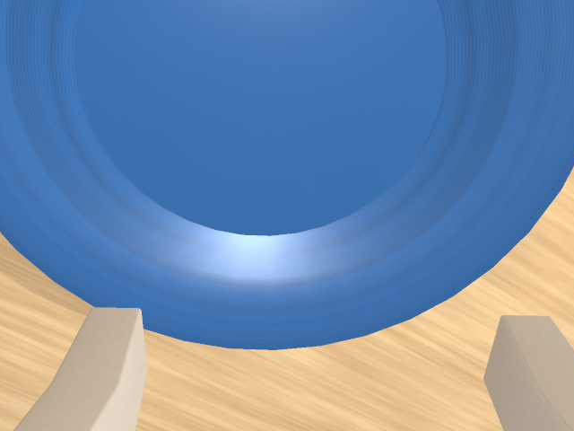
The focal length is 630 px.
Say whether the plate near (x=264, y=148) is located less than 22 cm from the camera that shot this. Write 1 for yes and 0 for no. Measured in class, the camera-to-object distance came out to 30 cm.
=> 0.
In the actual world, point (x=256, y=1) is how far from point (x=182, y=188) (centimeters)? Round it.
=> 10
